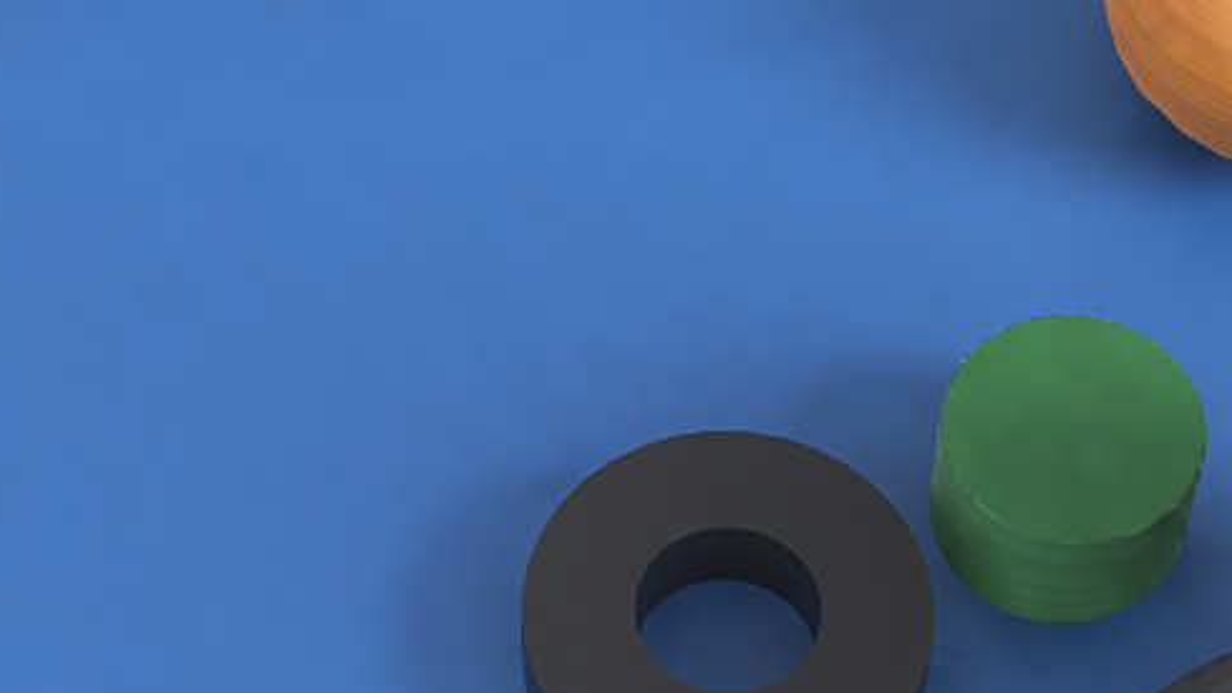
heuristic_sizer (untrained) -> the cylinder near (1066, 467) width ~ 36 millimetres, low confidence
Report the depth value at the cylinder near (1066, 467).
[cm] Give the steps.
True size ≈ 4.5 cm
Edges: (937, 438), (1193, 498)
Size in pixels = √((1193 − 937)² + (498 − 438)²) = 263 px
Focal length ≈ 4590 px
Distance from the camera = focal length × true size / size in pixels = 4590 × 4.5 / 263 = 78.5 cm
